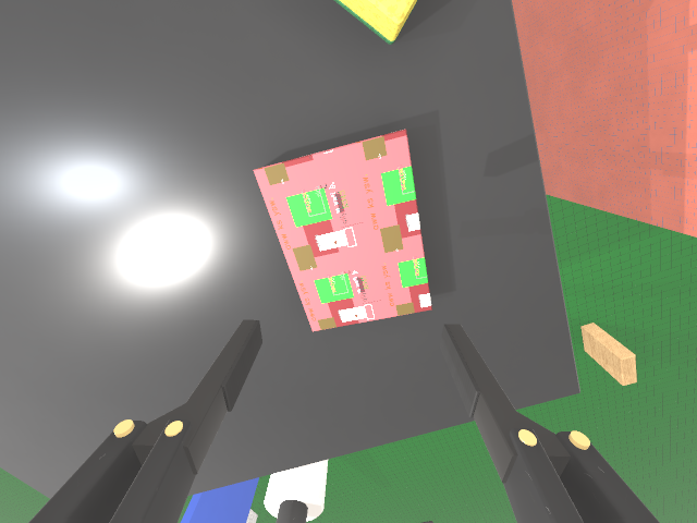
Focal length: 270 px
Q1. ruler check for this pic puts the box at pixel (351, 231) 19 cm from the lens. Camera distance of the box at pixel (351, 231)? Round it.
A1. 19 cm

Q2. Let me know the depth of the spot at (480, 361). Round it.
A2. approximately 9 cm

